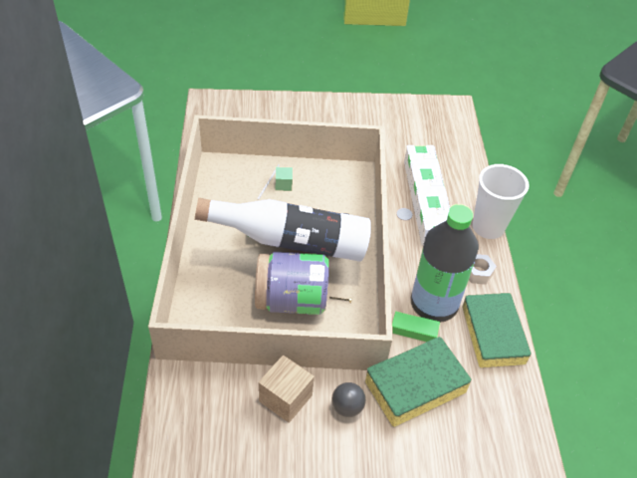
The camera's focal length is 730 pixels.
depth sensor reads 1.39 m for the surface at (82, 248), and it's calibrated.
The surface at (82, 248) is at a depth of 1.39 m.
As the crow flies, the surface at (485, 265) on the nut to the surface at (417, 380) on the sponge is 0.24 m.
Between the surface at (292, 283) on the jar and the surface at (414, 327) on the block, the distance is 0.18 m.
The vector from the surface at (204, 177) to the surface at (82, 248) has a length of 0.36 m.
